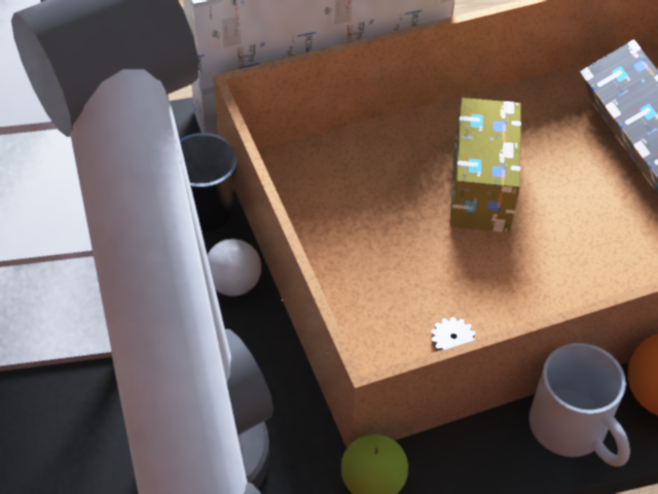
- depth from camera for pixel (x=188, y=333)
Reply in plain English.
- Measured from the camera, pixel (x=188, y=333) is 27.9 inches away.
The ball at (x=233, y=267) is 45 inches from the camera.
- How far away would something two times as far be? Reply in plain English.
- That would be 90 inches.
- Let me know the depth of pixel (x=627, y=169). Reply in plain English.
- The distance between the lens and pixel (x=627, y=169) is 51.1 inches.
